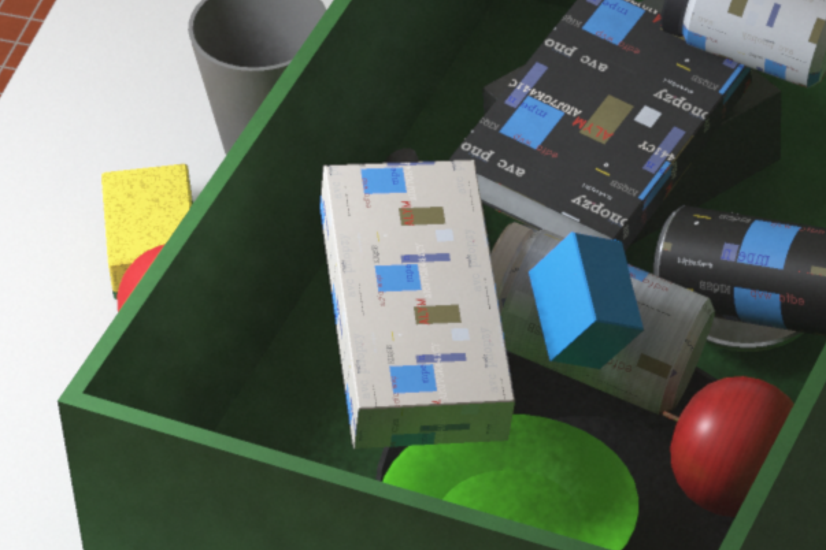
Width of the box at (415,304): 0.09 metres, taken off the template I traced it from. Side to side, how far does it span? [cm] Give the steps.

Real size ≈ 9.0 cm (your figure)
No estimate is needed, so the answer is 9.0 cm.
